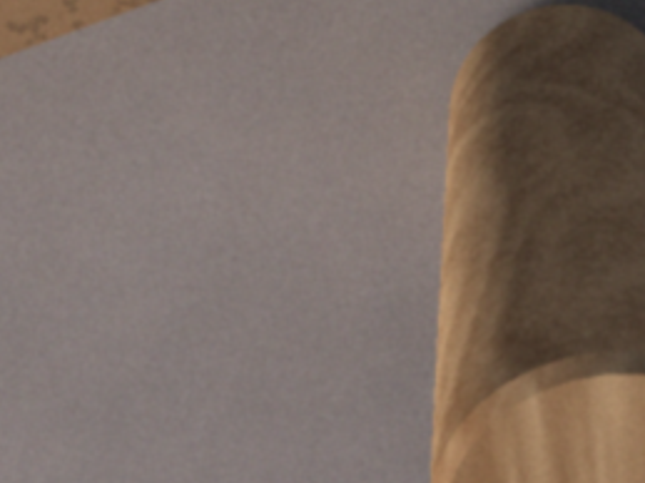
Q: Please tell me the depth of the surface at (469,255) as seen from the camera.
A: About 13.3 centimetres.
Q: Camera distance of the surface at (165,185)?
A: About 19.8 centimetres.
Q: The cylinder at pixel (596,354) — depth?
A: About 10.6 centimetres.
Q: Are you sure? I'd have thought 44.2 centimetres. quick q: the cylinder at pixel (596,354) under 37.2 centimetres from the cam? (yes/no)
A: Yes.
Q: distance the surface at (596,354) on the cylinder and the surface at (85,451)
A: About 12.9 centimetres.
